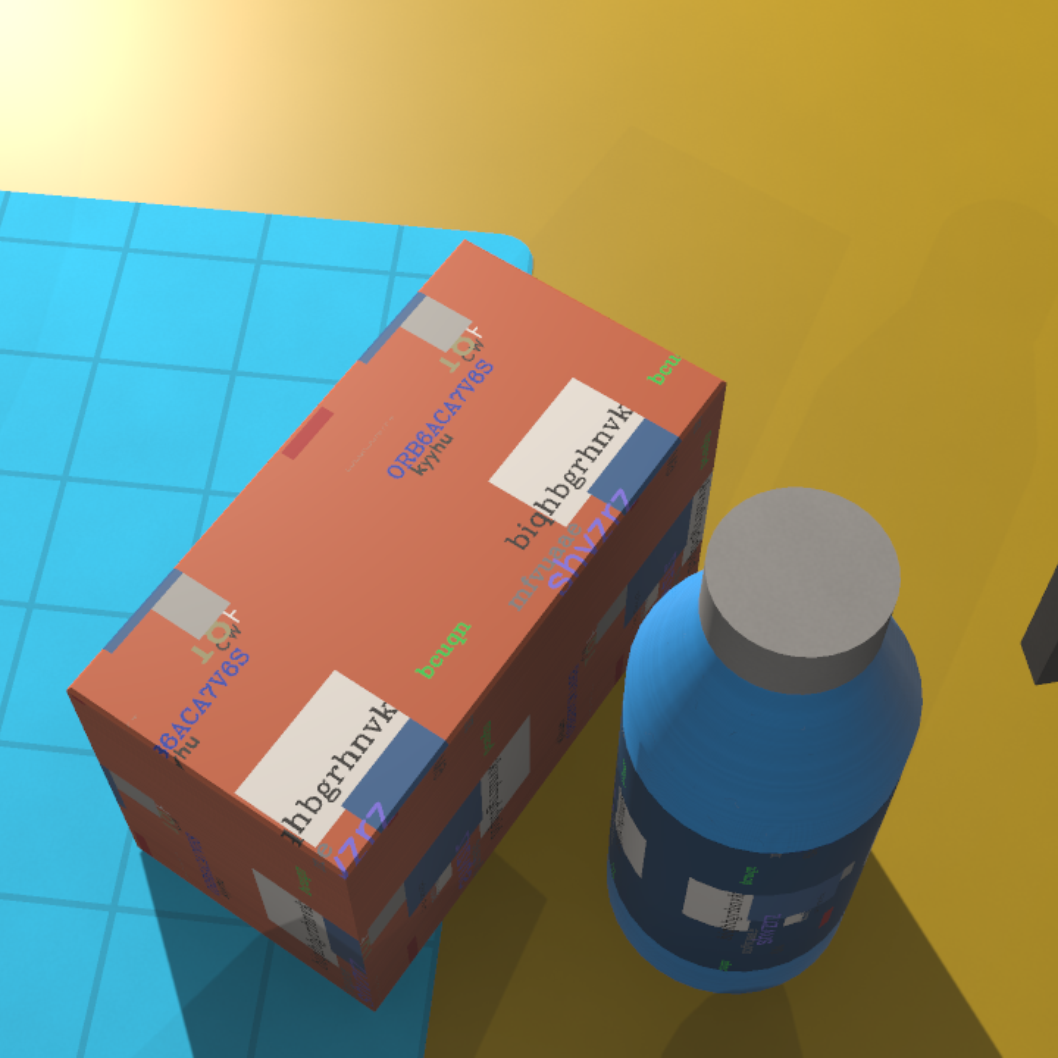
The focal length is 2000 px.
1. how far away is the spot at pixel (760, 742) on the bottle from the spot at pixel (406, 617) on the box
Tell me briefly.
Looks like 76 mm.
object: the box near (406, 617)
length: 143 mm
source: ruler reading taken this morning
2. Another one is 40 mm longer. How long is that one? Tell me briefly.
Going by the figure you gave, it's 183 mm.
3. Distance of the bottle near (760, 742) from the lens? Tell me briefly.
The depth is 320 mm.
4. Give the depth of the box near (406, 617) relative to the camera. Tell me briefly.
The depth is 365 mm.
